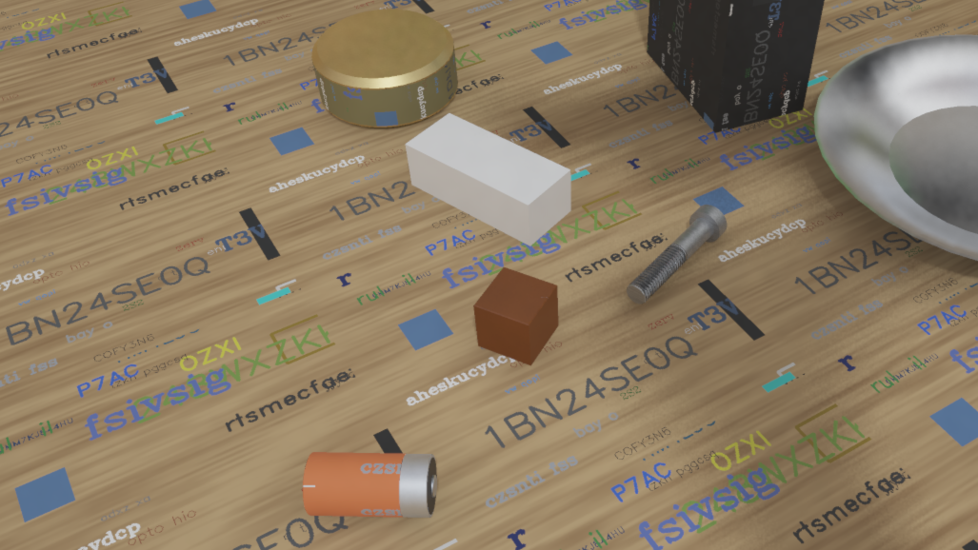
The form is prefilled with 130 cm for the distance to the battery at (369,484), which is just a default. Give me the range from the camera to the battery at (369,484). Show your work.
Physical size: about 2.5 cm
Opposite edges: (369, 515), (370, 452)
Apparent size = sqrt((370 - 369)^2 + (515 - 452)^2) = 63 px
Focal length: about 990 px
Distance = focal length * physical size / apparent size = 990 * 2.5 / 63 = 39.3 cm
